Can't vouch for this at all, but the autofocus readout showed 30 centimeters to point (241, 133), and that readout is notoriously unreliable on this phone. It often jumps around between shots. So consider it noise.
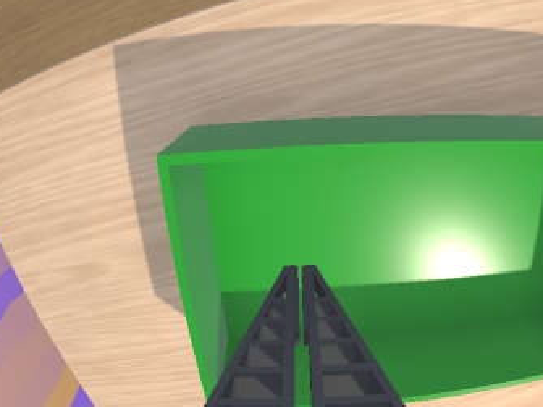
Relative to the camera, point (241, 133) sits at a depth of 26.3 centimeters.
